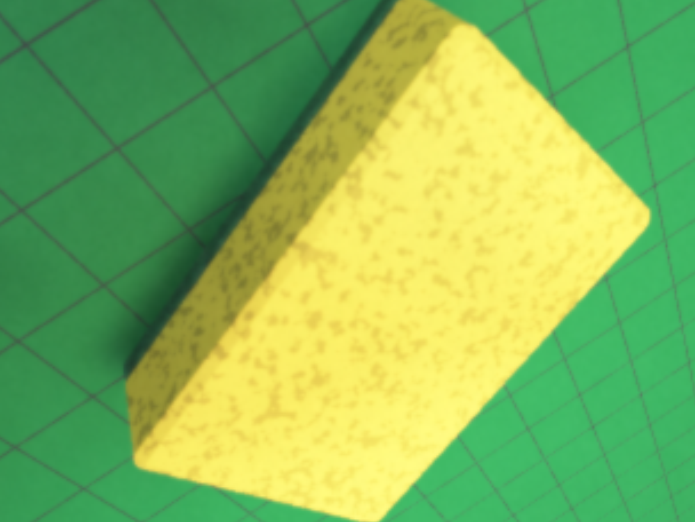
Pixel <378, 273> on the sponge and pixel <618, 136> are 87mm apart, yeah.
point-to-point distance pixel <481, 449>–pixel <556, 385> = 35mm
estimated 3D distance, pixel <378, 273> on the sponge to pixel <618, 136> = 87mm
